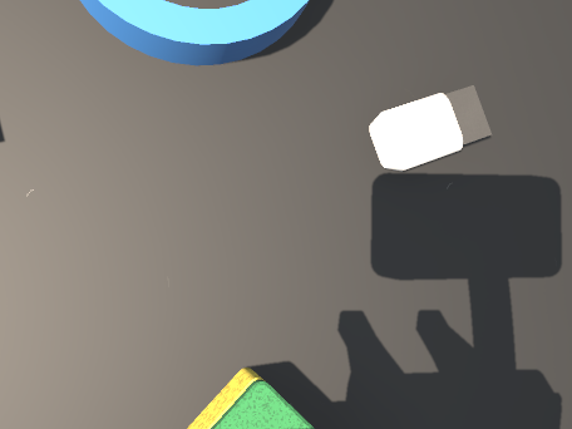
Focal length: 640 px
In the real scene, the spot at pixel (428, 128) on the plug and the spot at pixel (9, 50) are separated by 16cm, point to point.
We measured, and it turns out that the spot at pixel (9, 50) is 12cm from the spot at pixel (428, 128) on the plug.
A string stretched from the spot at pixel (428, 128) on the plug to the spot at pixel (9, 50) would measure 12cm.
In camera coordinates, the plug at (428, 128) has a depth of 19.1cm.
